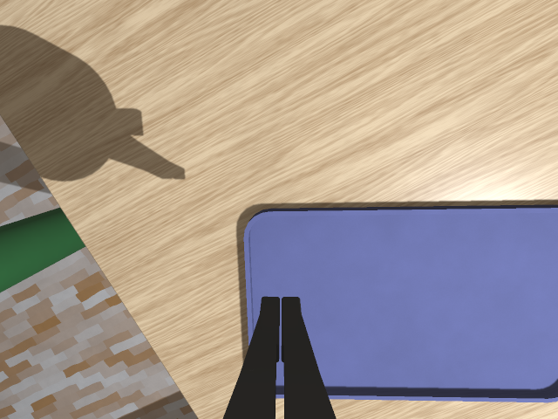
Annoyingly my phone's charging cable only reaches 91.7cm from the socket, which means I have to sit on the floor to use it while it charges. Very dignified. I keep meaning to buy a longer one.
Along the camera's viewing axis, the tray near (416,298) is 29.4cm out.
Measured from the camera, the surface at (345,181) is 28cm away.
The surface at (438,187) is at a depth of 27.7cm.
